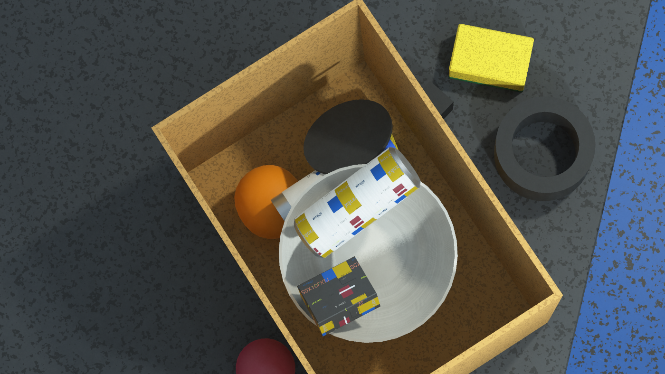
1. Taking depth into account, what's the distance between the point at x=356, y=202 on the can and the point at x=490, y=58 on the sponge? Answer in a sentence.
It comes to 0.31 meters.
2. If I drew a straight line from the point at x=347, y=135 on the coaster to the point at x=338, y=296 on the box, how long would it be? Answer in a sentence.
I get 0.19 meters.
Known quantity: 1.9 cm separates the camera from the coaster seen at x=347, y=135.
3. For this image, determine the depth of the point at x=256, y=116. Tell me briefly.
1.99 meters or so.
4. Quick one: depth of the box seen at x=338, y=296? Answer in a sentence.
It's about 1.82 meters away.
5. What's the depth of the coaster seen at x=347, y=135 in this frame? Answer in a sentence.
It looks closer to 1.91 meters, so I'd double-check that 1.9 cm.
